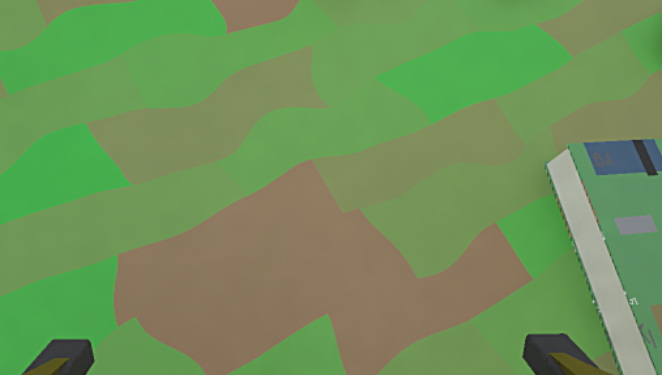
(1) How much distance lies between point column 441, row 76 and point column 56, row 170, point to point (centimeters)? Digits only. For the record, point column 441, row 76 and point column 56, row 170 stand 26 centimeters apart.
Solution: 26
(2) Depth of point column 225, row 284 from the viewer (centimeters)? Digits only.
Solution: 24.2
